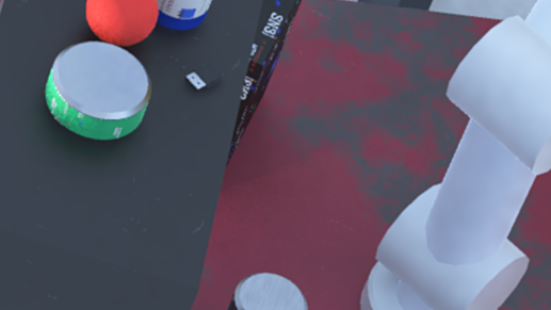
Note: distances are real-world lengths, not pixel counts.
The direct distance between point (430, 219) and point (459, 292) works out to 0.08 m.
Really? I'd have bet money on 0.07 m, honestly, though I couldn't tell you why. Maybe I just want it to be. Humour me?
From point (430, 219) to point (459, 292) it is 0.08 m.
